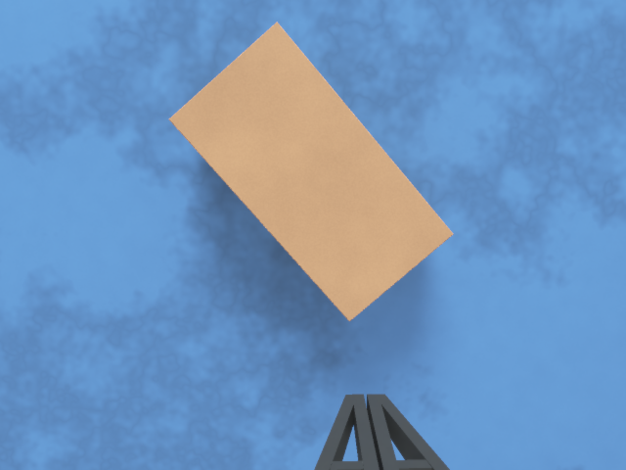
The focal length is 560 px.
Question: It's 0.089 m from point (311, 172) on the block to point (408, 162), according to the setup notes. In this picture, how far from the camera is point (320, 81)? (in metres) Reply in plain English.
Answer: The camera is 0.265 m from point (320, 81).

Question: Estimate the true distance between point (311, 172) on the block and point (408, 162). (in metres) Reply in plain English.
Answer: The stated value is 0.089 m.

